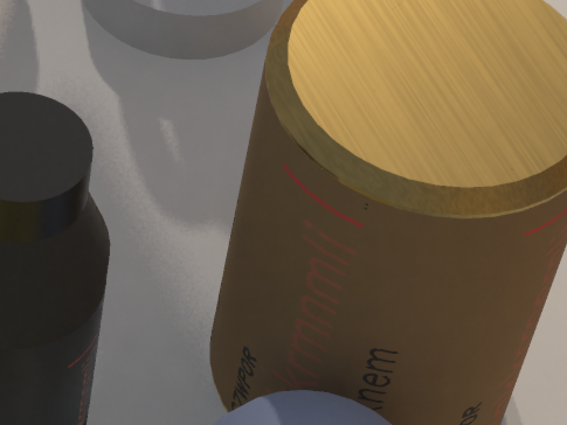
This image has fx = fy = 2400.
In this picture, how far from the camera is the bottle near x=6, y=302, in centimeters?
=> 49.7 centimeters
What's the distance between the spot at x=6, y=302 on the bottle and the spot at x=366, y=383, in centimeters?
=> 8.6 centimeters
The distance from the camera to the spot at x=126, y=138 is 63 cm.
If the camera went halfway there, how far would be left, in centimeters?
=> 31.5 centimeters
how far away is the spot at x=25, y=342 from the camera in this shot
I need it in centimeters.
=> 50.6 centimeters
